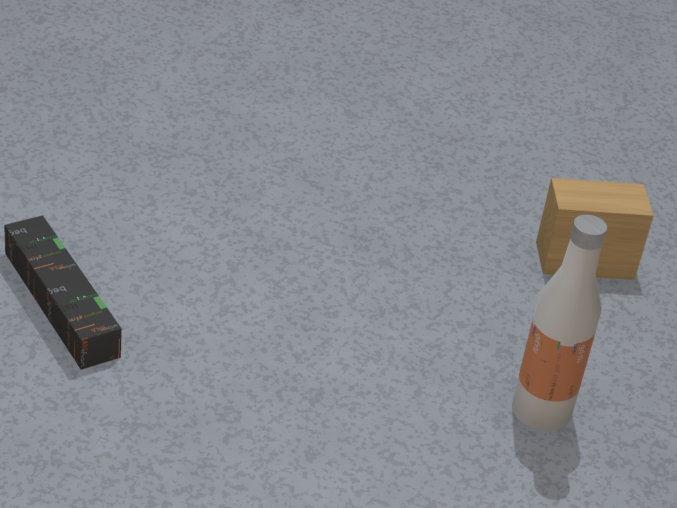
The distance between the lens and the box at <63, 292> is 1.54 m.
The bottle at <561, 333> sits 1.44 m from the camera.
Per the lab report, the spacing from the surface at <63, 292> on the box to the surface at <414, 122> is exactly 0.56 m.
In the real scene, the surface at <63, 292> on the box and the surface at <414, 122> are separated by 0.56 m, point to point.
